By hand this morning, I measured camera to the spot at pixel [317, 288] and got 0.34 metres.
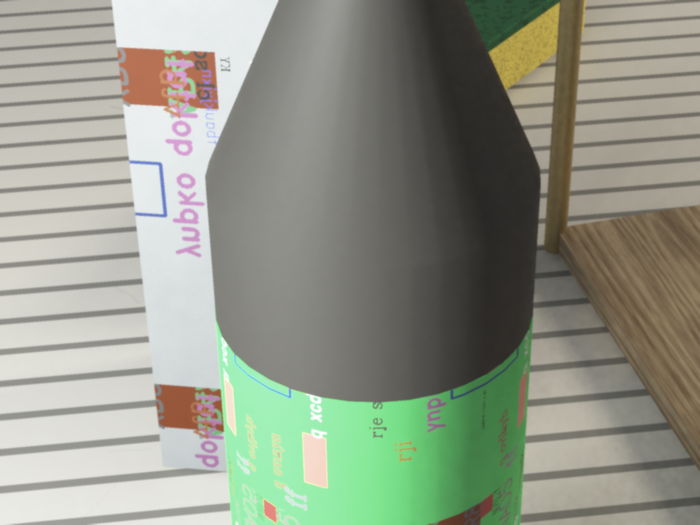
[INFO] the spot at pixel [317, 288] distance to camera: 0.34 metres.
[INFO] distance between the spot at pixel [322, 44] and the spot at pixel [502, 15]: 0.45 metres.
